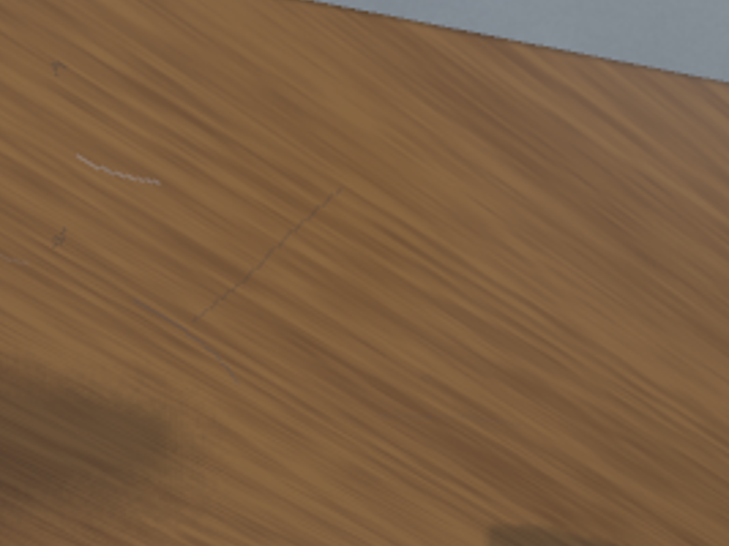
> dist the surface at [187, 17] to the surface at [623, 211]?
66 mm.
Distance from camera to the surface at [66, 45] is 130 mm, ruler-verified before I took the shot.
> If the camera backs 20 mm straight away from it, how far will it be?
150 mm.
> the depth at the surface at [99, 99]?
134 mm.
